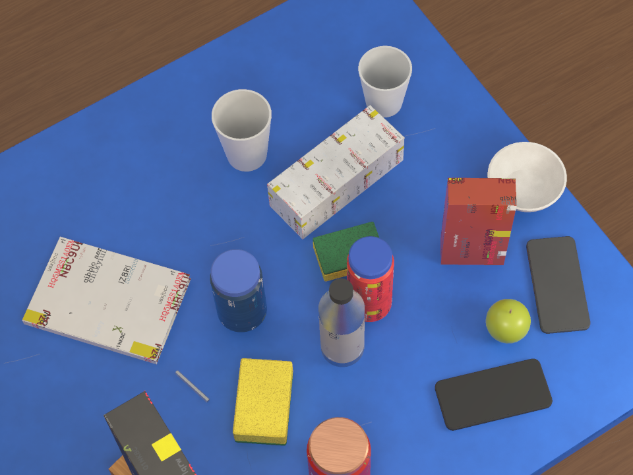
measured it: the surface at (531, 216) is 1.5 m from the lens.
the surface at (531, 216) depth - 1.5 m
